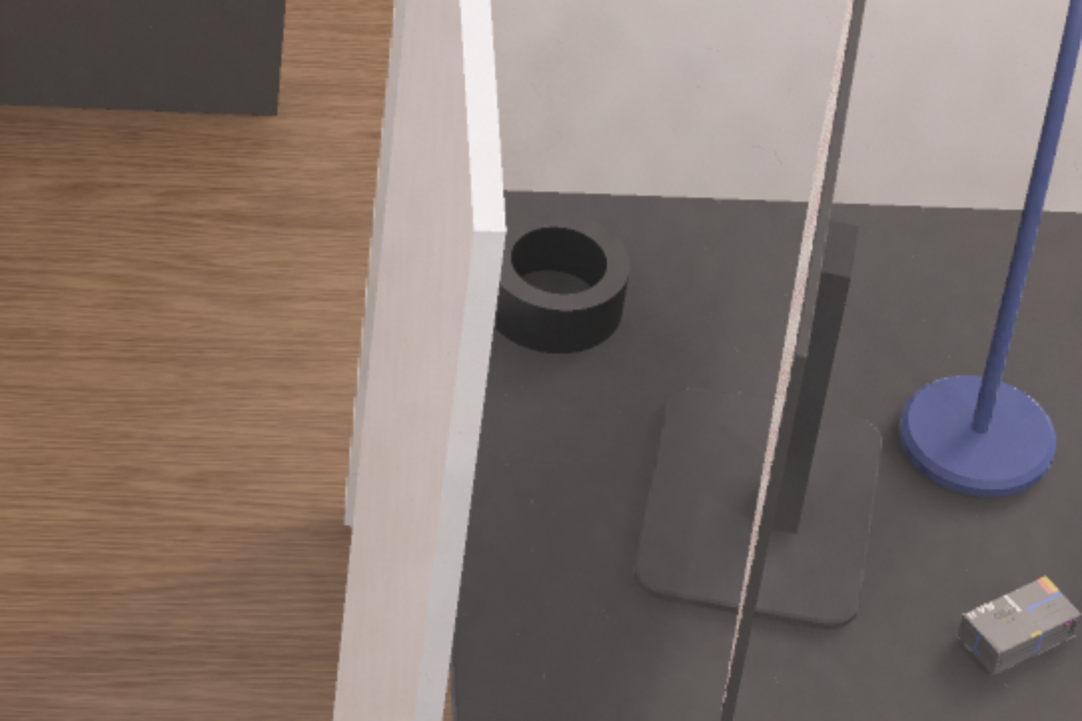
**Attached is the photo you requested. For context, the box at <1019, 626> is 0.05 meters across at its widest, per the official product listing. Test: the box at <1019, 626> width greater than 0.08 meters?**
No.

